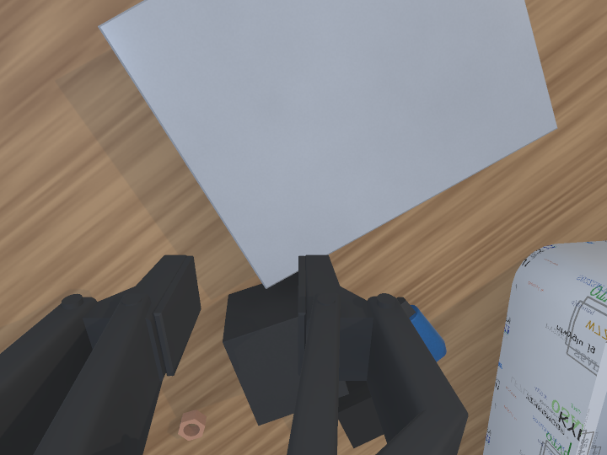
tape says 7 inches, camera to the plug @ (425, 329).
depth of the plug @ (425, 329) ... 7 inches
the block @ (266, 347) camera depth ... 5 inches
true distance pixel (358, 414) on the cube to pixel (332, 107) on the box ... 6 inches
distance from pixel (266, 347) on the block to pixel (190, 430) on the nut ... 4 inches
